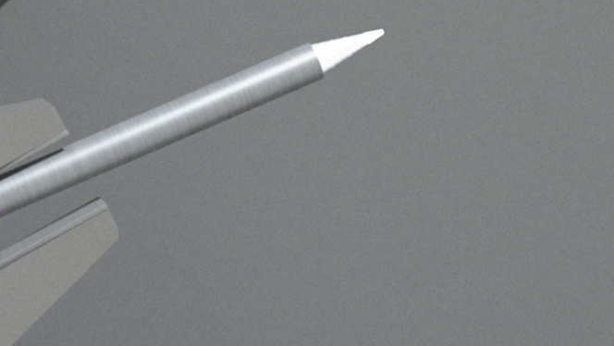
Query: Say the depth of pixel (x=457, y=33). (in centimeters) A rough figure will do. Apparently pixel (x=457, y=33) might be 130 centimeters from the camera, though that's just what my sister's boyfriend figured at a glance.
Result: roughly 147 centimeters
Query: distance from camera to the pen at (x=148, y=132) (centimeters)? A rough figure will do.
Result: roughly 49 centimeters
